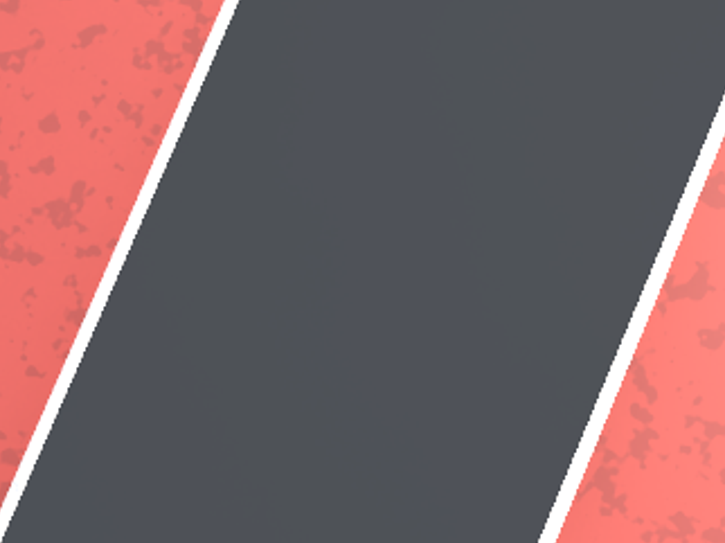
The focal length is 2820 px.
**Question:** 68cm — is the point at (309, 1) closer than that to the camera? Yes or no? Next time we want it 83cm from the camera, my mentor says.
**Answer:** yes

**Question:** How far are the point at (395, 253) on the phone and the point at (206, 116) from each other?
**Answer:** approximately 3cm

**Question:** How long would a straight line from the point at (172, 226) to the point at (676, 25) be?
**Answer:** approximately 7cm

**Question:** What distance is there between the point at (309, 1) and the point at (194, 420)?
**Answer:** approximately 6cm

